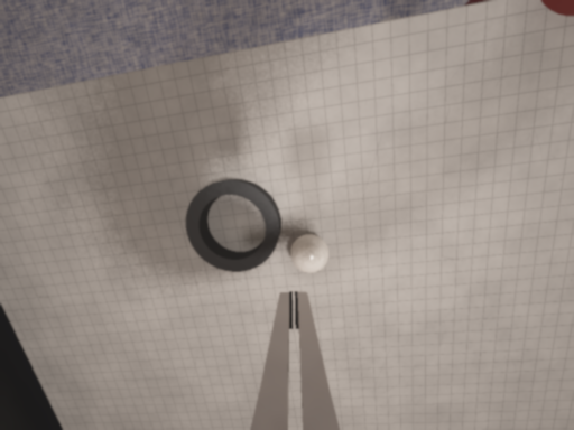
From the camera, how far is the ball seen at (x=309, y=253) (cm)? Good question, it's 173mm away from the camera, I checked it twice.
17.3 centimeters.
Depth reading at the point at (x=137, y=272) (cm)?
22.5 centimeters.
